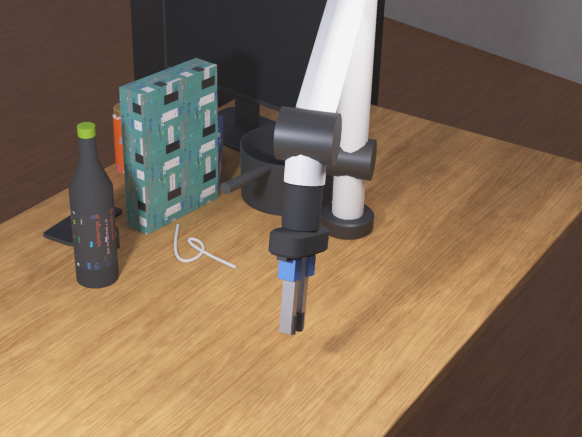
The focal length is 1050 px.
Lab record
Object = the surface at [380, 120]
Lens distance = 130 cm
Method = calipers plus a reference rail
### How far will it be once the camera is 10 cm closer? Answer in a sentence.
It works out to 120 cm.

